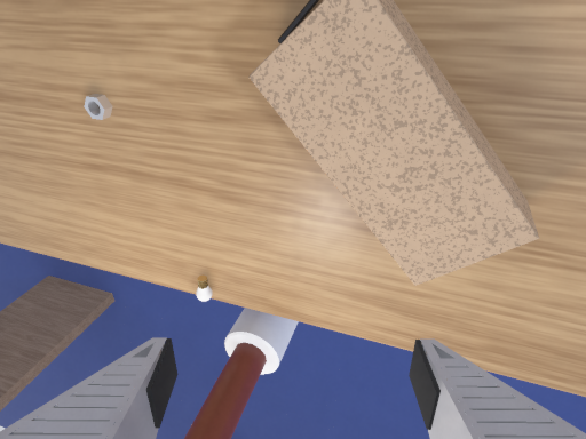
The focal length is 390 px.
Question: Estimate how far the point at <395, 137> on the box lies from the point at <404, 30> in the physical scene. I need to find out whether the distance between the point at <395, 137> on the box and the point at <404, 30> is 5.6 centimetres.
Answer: approximately 7.5 centimetres

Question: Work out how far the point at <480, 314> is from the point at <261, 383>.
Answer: approximately 205.7 centimetres

